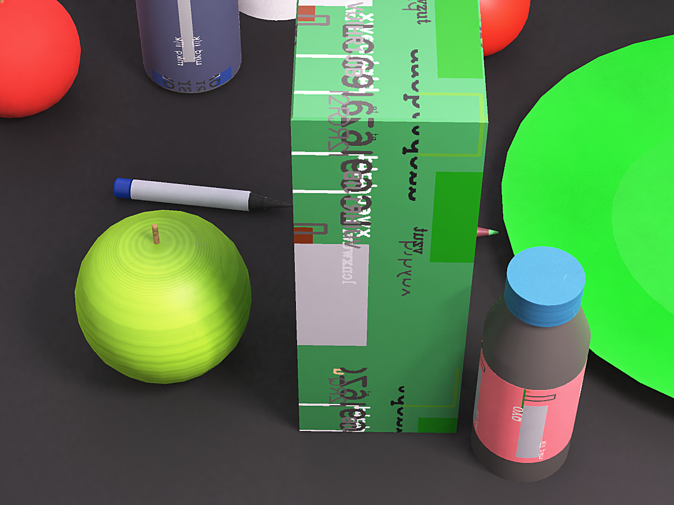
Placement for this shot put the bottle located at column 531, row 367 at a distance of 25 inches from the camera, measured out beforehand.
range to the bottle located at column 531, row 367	25 inches.
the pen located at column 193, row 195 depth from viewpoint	32 inches.
